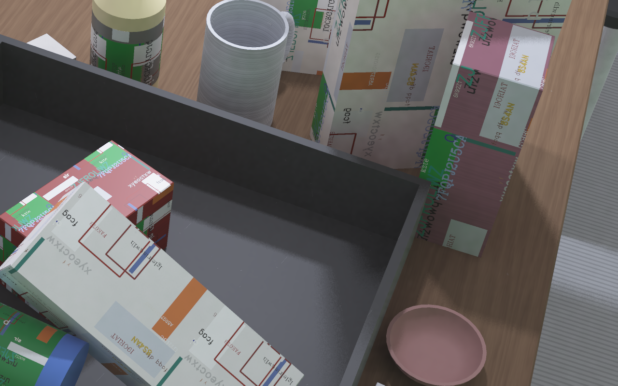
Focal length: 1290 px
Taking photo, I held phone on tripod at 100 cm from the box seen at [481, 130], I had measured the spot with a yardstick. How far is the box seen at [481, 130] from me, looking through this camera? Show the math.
Depth = 100.0 cm (given)
So the depth is 100.0 cm.
